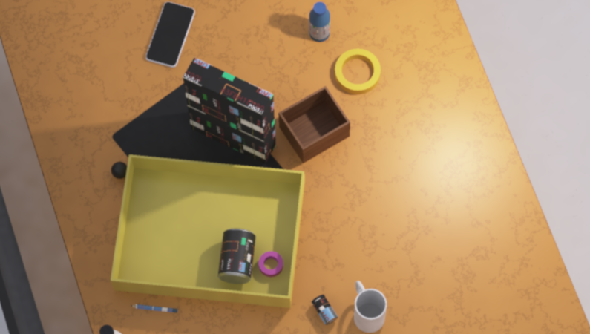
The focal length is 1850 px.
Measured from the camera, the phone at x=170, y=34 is 4.4 m away.
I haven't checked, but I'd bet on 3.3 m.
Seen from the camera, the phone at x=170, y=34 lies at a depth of 4.4 m.
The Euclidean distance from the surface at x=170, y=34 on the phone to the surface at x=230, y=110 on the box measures 0.4 m.
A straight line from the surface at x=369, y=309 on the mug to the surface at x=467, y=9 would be 1.3 m long.
